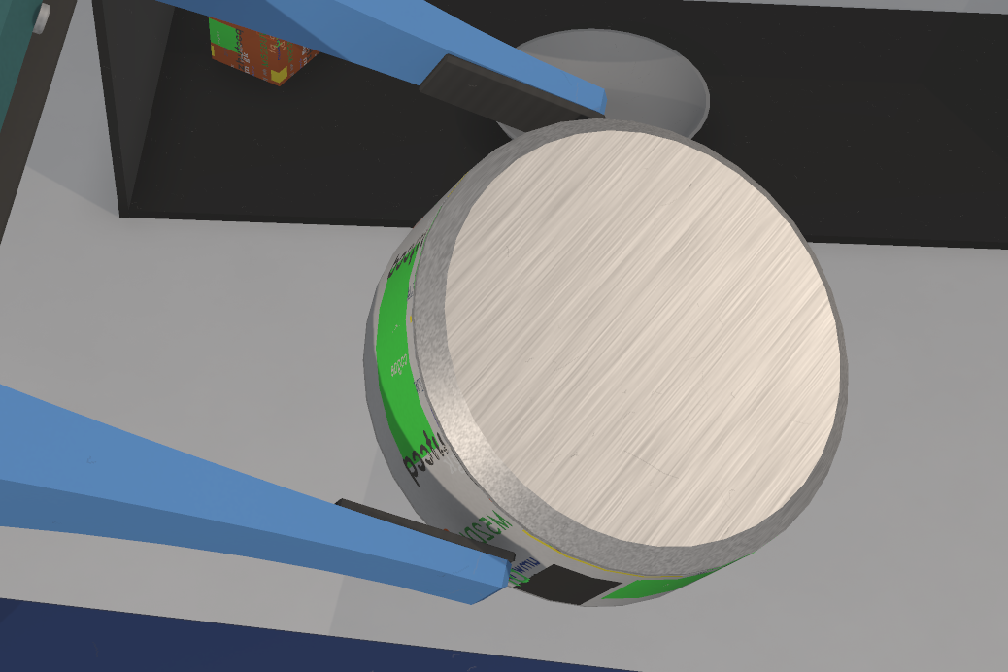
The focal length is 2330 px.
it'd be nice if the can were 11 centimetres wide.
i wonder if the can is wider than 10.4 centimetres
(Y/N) N.
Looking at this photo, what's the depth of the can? About 40.5 centimetres.
